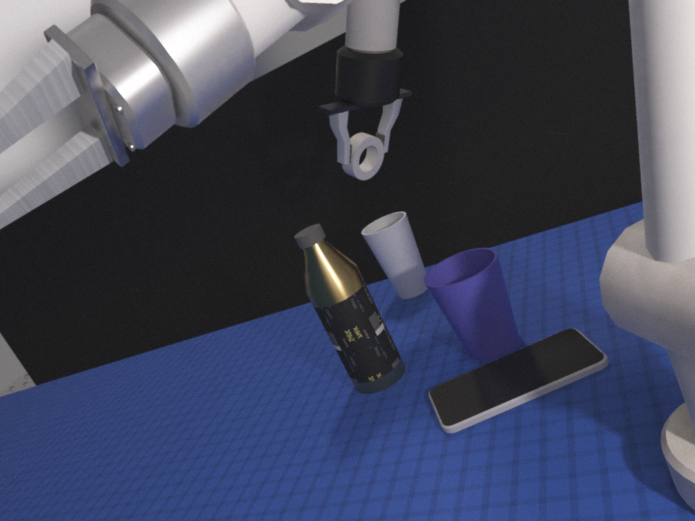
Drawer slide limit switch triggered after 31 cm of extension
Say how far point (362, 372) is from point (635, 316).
35.2 cm.
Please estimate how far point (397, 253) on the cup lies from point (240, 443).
31.7 cm.
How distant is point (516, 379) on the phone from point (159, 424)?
50.7 cm.
